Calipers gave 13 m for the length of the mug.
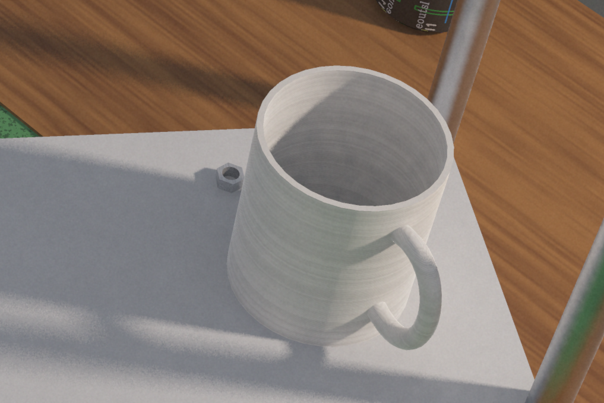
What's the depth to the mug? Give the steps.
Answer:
13 m can't be right, so I'll go by the picture.
Real size ~ 13.0 cm
Edge pixels: (329, 346), (352, 66)
Size in pixels = sqrt((352 - 329)**2 + (346 - 66)**2) = 281 px
Focal length ~ 1900 px
Depth = focal length * real size / size in pixels = 1900 * 13.0 / 281 = 87.9 cm
